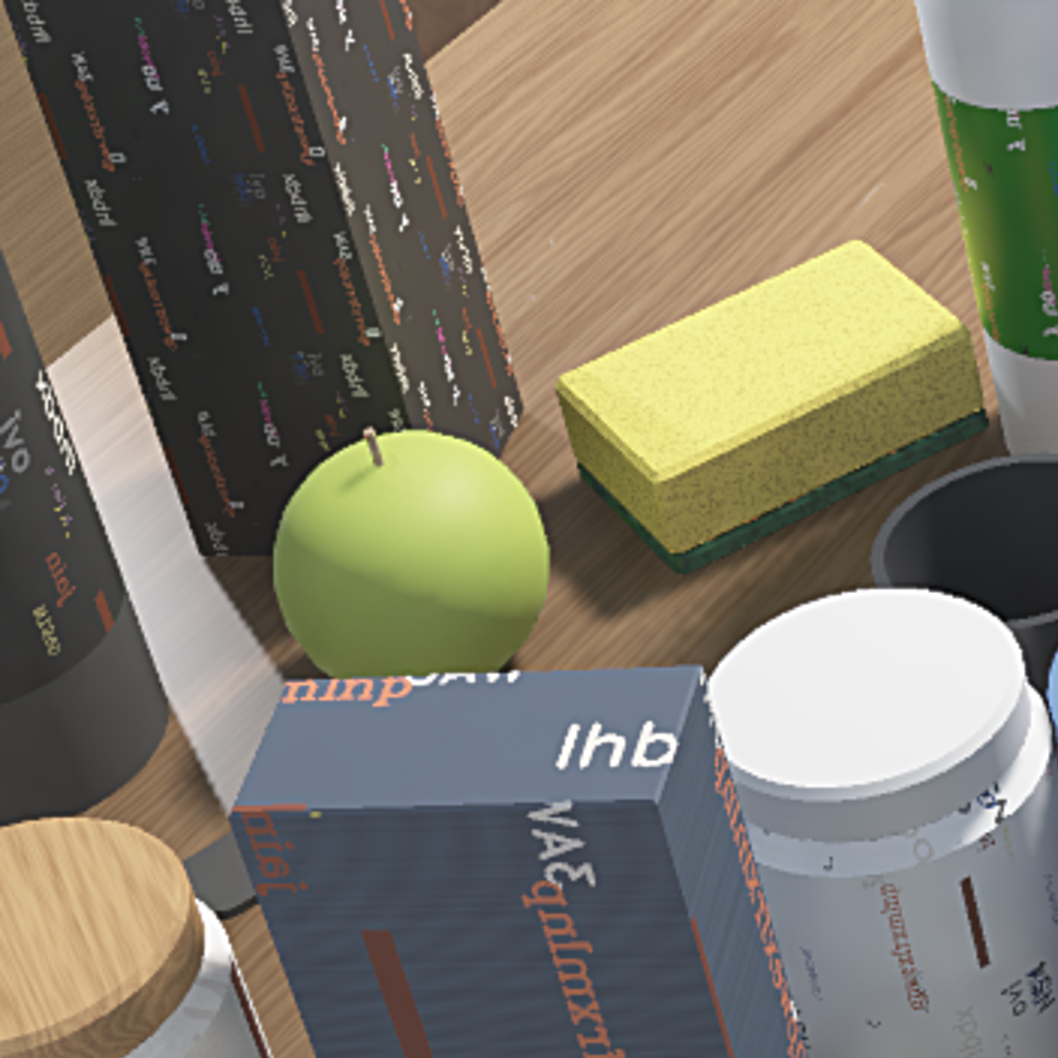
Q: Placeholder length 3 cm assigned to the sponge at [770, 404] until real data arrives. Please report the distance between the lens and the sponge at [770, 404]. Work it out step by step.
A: Physical size ≈ 10.7 cm
Edge pixels: (594, 489), (955, 318)
Apparent size = √((955 − 594)² + (489 − 318)²) = 399 px
Focal length ≈ 4310 px
Depth = focal length × physical size / apparent size = 4310 × 10.7 / 399 = 115.6 cm
